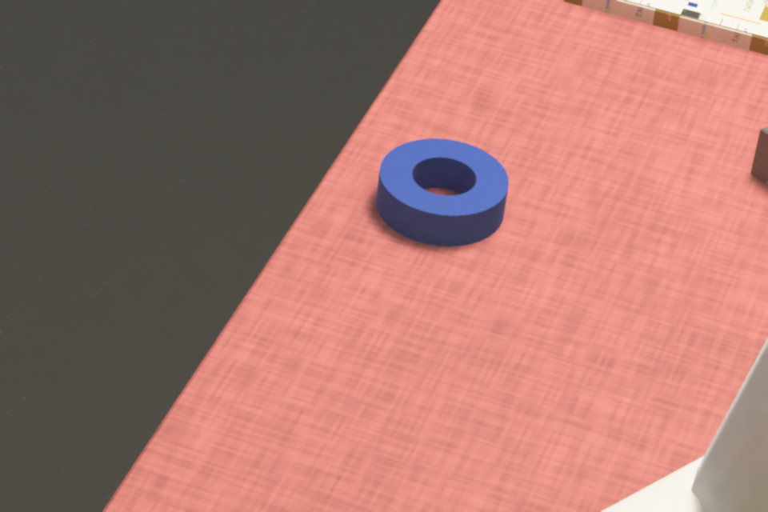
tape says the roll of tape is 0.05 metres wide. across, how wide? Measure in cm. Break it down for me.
Real size ≈ 5.0 cm, as given
No estimate is needed, so the answer is 5.0 cm.
